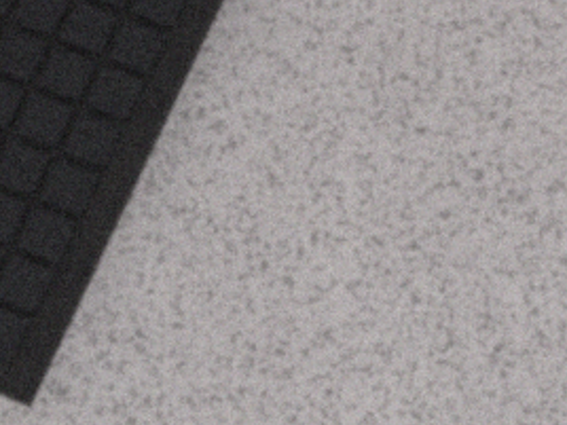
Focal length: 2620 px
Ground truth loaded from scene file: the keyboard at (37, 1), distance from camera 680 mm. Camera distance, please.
680 mm, as you mentioned.
